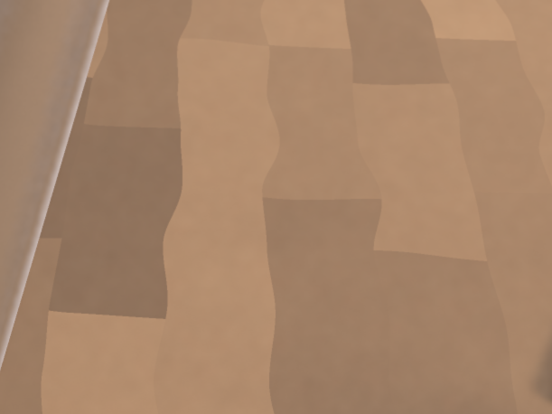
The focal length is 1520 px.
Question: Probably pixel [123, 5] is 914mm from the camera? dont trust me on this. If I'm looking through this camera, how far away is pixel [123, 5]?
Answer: 1005mm.

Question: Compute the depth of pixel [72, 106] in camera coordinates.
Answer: 345mm.

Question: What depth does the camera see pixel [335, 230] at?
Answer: 805mm.

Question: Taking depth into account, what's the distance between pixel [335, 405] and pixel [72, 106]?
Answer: 371mm.

